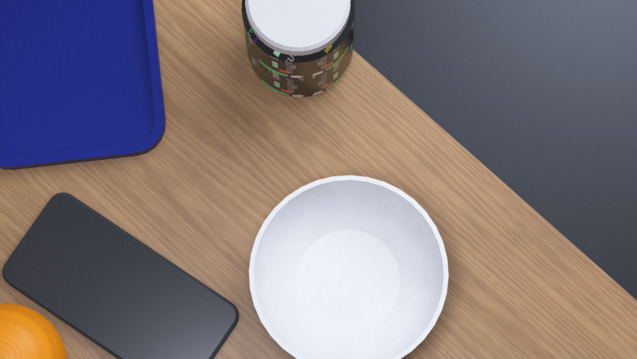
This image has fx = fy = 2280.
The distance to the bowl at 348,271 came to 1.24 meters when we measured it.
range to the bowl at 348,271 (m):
1.24
